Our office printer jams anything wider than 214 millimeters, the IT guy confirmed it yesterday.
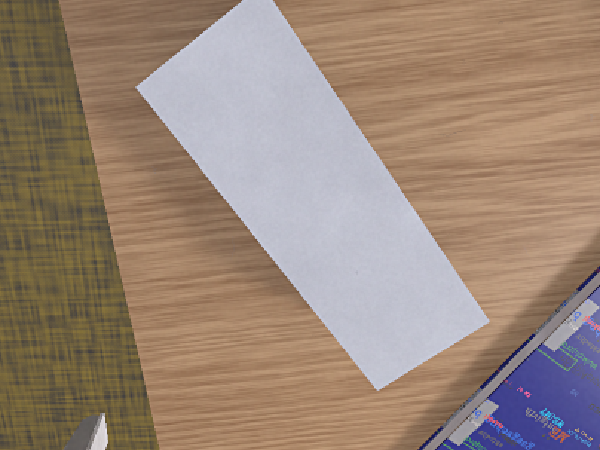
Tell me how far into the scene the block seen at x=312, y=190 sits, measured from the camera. 198 millimeters.
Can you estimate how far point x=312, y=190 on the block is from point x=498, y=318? That's roughly 137 millimeters.
